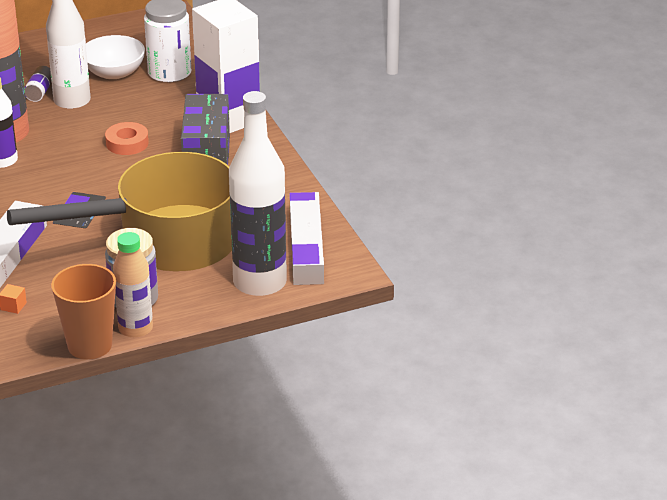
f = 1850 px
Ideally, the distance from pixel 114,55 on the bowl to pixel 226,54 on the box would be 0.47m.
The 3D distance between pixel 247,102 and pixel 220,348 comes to 1.19m.
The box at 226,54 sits 2.85m from the camera.
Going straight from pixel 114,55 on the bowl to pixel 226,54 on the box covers 0.33m.
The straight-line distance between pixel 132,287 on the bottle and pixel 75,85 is 0.62m.
